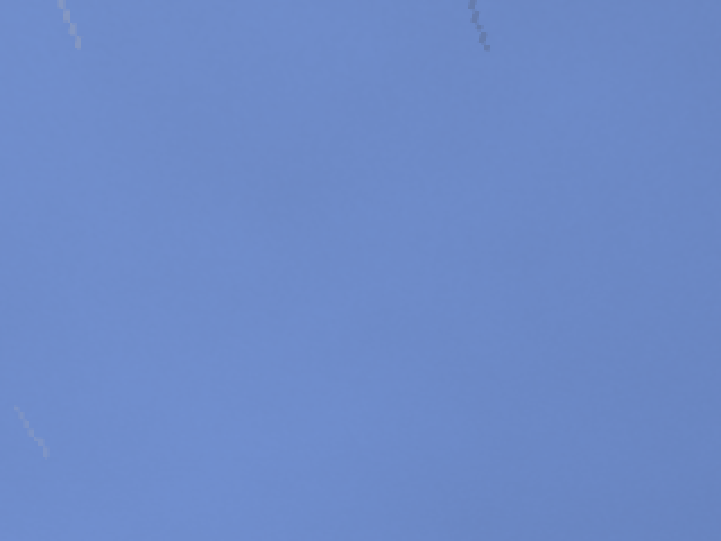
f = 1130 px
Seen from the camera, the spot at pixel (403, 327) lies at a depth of 13.2 centimetres.
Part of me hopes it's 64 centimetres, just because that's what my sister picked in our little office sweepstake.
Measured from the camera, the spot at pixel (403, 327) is 13.2 centimetres away.
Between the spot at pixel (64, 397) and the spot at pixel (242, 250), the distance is 3.2 centimetres.
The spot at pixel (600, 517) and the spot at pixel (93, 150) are 7.6 centimetres apart.
